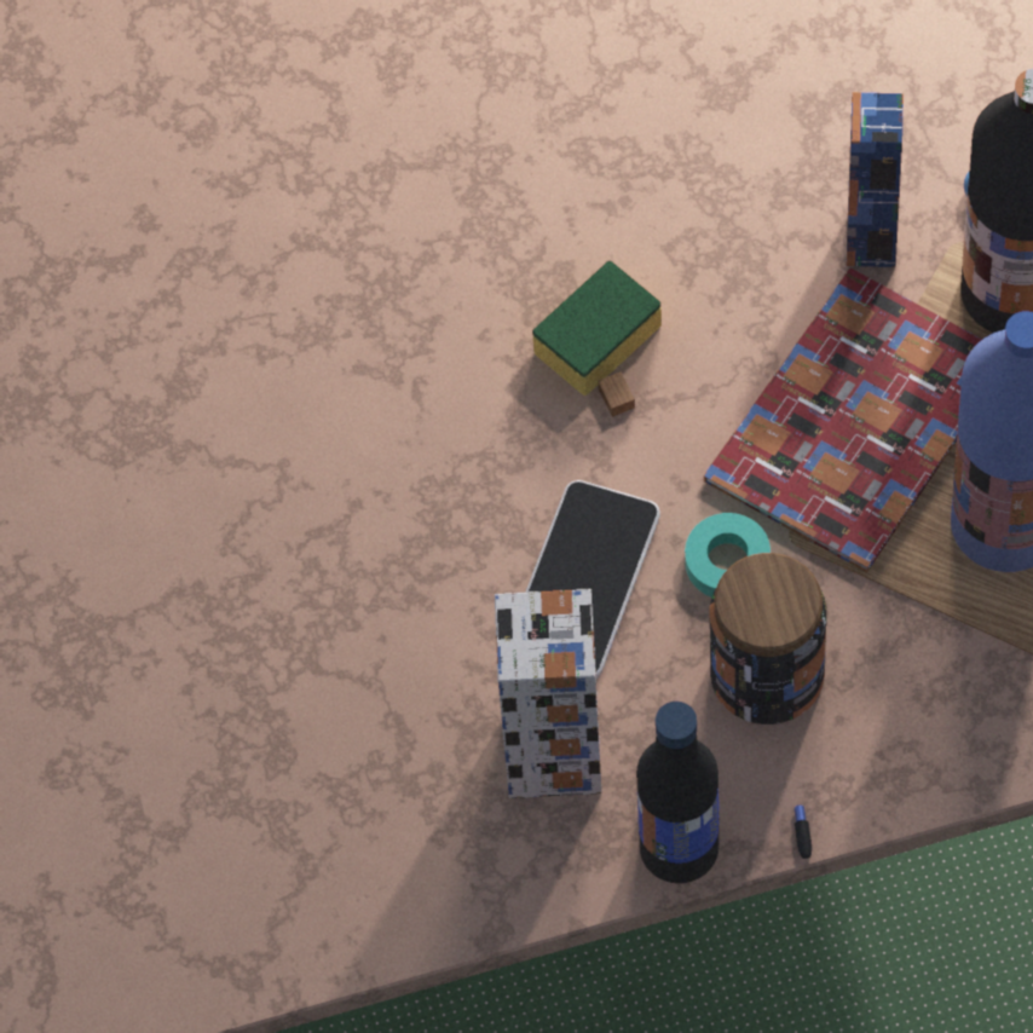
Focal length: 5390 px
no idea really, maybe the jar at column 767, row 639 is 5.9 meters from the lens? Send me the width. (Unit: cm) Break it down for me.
Depth ≈ 401.2 cm
Edge pixels: (710, 638), (825, 638)
Apparent size = 825 − 710 = 115 px
Physical size = depth × apparent size / focal length = 401.2 × 115 / 5390 = 8.6 cm
